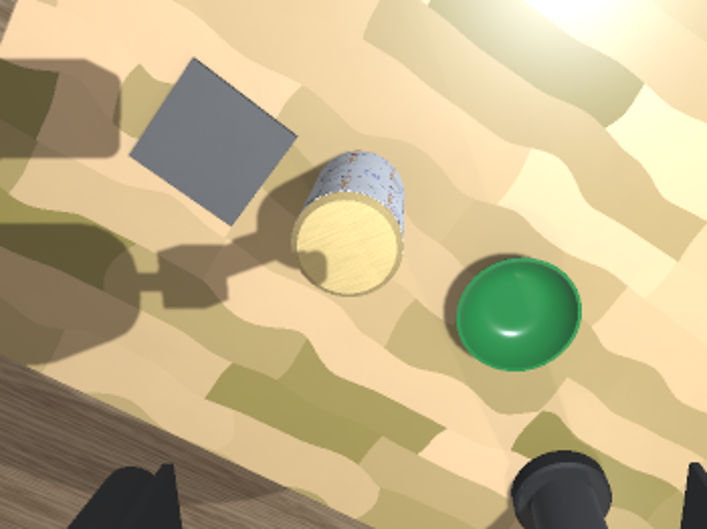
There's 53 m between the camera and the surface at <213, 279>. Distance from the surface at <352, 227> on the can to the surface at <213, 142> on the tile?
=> roughly 16 cm
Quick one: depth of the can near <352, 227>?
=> roughly 38 cm
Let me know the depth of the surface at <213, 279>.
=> About 53.4 cm, going by the photo. Is 53 m a typo?
